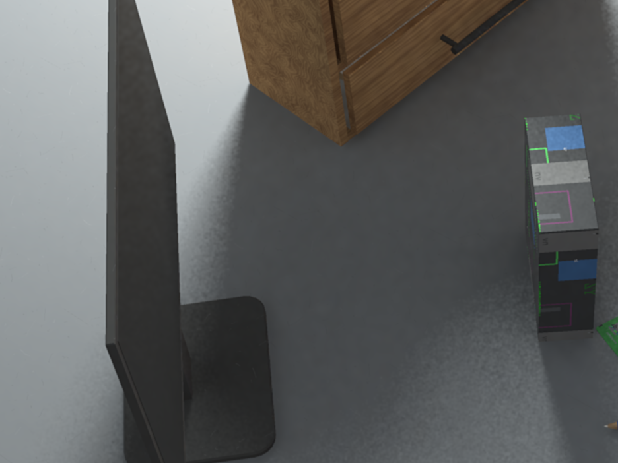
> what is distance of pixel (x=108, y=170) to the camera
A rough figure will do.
roughly 129 cm
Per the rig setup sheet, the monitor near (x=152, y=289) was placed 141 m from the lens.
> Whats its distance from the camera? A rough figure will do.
I think there's been a mix-up: it looks like 141 cm, not 141 m.
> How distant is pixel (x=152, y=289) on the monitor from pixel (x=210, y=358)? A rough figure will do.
roughly 30 cm
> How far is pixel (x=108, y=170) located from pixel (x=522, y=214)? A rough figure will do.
roughly 66 cm
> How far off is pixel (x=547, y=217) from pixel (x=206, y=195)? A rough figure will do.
roughly 51 cm
